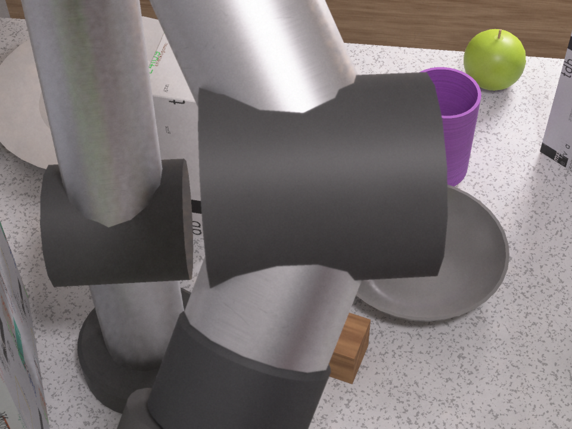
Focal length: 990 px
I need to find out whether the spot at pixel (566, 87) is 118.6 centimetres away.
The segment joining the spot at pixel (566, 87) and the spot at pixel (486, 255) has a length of 17 centimetres.
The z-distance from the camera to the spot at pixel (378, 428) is 76.9 centimetres.
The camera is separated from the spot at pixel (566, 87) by 88 centimetres.
